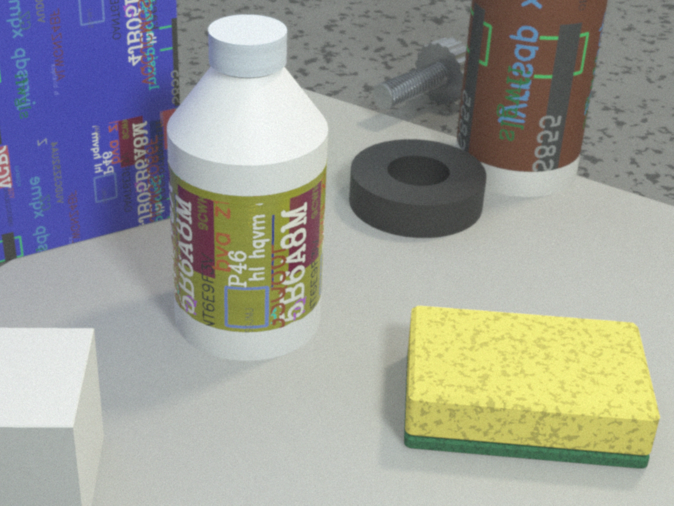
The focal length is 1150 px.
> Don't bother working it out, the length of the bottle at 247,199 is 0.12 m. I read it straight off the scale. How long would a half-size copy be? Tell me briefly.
That comes to 0.06 m.
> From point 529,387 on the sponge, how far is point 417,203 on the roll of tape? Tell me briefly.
I get 0.127 m.
